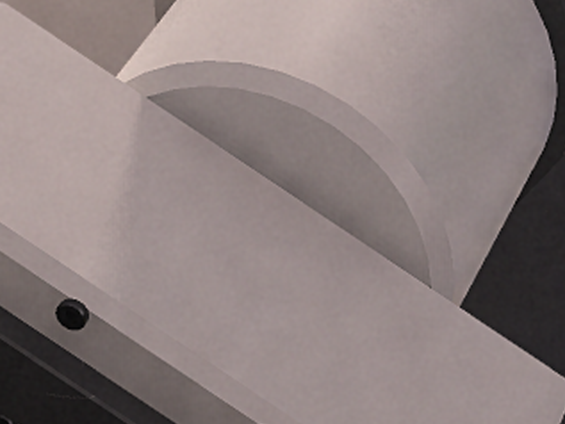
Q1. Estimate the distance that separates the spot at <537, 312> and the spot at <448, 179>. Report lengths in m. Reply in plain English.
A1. Just about 0.261 m.

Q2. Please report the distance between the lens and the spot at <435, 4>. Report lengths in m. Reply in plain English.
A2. 0.503 m or so.

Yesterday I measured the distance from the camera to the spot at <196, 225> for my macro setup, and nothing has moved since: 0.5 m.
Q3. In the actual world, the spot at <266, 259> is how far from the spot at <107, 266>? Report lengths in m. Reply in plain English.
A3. Straight line: 0.032 m.

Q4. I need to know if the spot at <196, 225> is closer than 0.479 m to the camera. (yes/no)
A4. No

